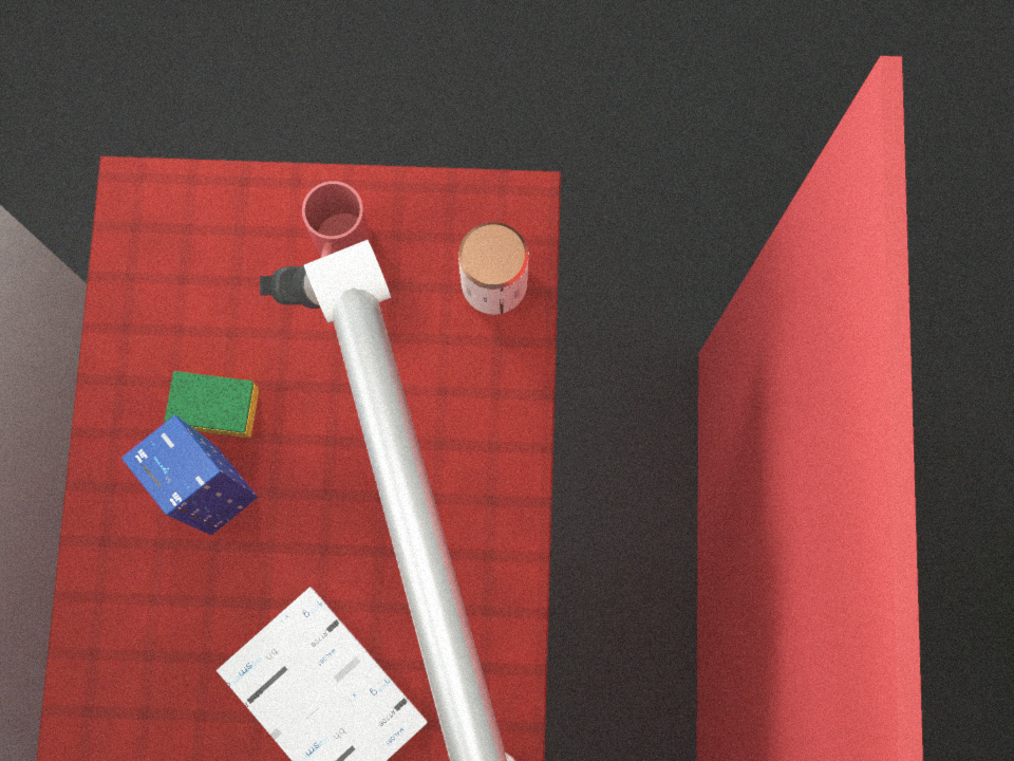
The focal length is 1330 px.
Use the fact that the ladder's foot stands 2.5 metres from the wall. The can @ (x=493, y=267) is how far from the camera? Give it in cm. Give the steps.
True span ≈ 7.1 cm
Opposite edges: (459, 268), (527, 268)
Span in the image = 527 − 459 = 68 px
Depth = focal length × true span / span in the image = 1330 × 7.1 / 68 = 138.9 cm
